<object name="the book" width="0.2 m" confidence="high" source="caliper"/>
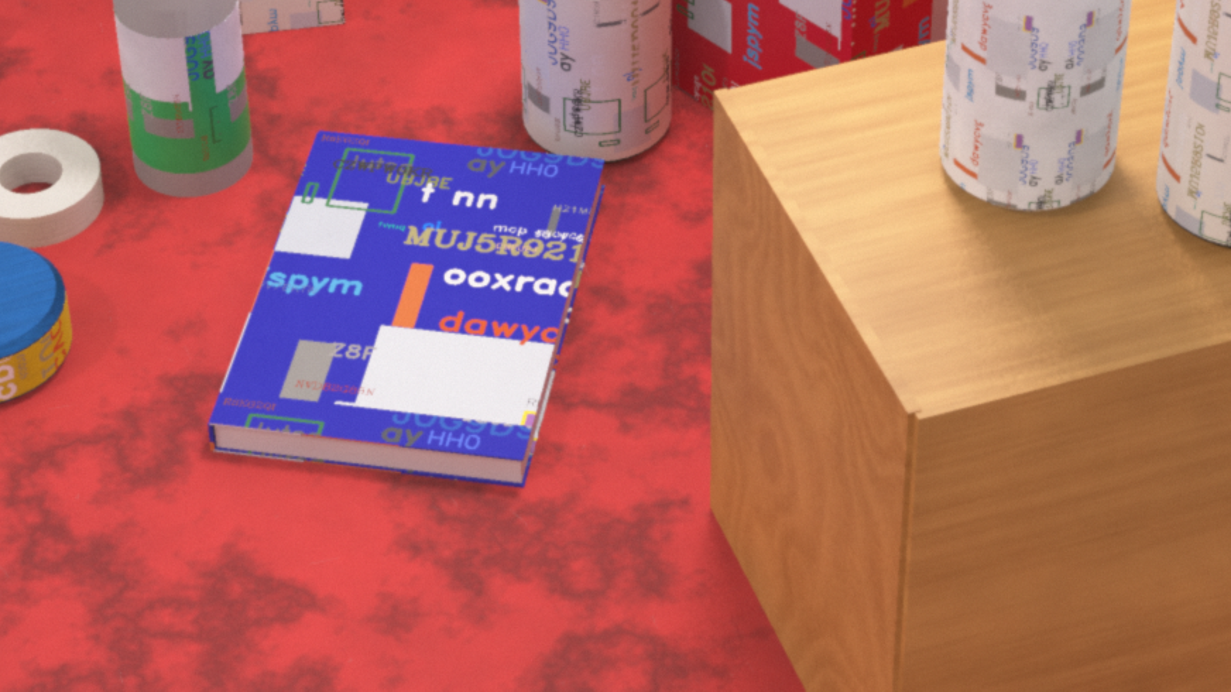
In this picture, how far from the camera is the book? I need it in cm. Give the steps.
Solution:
Real size ≈ 20.0 cm (your figure)
Opposite edges: (259, 287), (566, 324)
Size in pixels = sqrt((566 - 259)^2 + (324 - 287)^2) = 309 px
Focal length ≈ 3450 px
Depth = focal length * real size / size in pixels = 3450 * 20.0 / 309 = 223.3 cm
